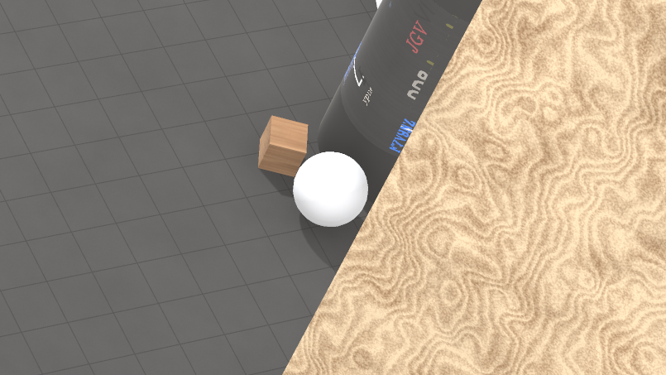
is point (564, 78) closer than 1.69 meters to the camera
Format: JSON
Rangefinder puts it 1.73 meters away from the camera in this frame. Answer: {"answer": false}
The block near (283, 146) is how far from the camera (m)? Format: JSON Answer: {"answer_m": 2.11}
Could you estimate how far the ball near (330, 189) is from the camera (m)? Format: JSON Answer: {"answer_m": 2.08}
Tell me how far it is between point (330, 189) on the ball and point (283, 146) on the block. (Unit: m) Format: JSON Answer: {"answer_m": 0.05}
